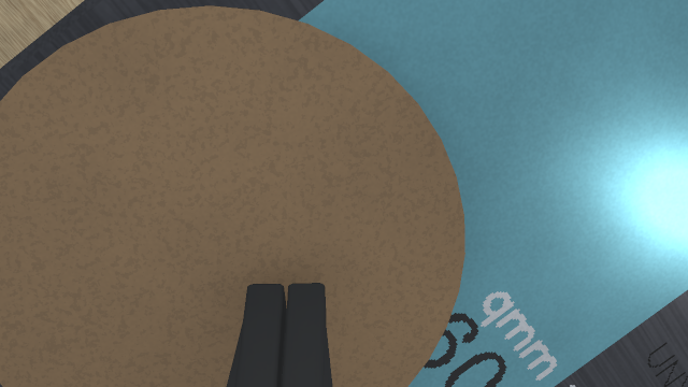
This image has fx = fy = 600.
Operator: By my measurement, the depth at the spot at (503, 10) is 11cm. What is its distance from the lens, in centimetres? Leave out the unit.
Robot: 11
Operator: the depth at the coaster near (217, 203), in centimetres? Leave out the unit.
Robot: 10.8
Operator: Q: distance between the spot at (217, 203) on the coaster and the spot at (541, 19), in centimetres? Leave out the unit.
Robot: 6.8
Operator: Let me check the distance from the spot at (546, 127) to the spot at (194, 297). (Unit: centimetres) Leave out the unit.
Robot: 7.5
